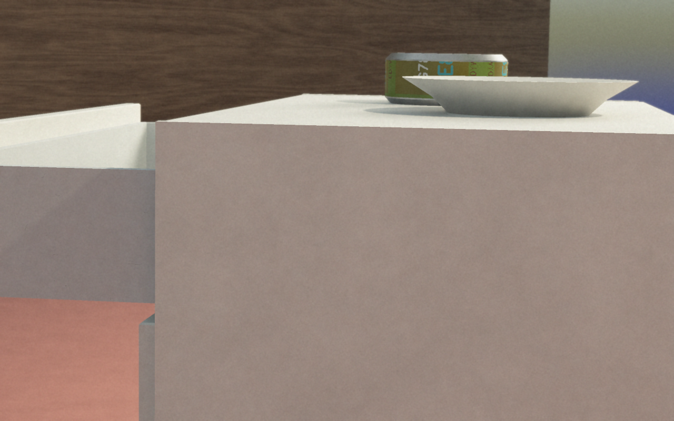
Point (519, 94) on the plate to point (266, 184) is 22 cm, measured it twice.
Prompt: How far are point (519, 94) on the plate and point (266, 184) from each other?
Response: 22 cm

